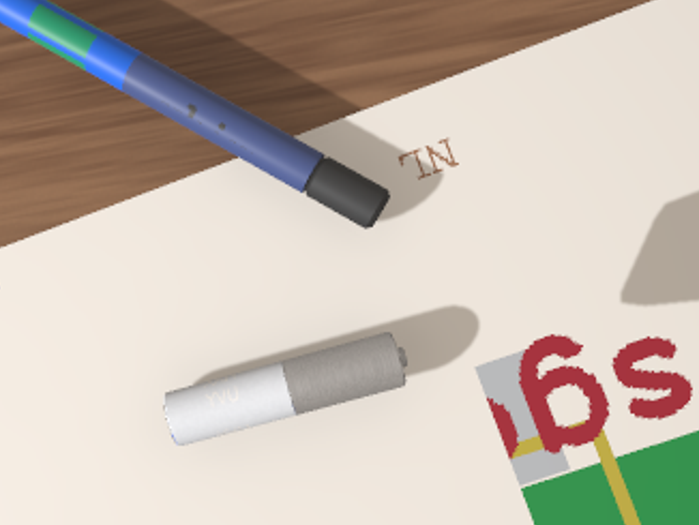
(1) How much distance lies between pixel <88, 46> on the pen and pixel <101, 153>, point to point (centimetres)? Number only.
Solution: 2.2
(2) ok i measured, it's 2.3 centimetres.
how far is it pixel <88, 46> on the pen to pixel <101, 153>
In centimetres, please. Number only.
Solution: 2.3
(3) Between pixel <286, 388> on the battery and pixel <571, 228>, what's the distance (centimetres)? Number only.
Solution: 6.6
